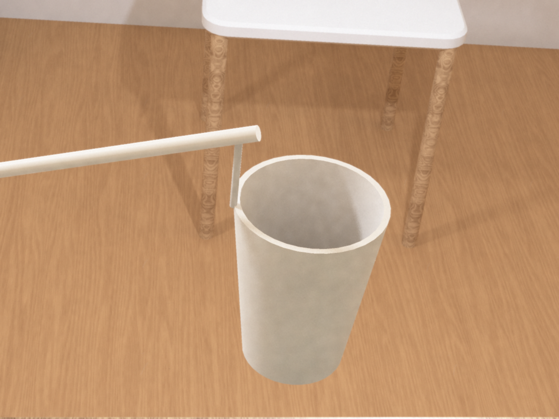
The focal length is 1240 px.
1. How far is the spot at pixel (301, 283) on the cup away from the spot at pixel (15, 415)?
145.4 centimeters
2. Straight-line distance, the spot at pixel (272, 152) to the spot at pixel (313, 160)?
192.7 centimeters
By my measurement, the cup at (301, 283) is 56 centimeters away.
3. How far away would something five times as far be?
280 centimeters
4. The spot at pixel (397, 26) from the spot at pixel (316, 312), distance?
157.6 centimeters
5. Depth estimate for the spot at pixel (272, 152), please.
259.7 centimeters
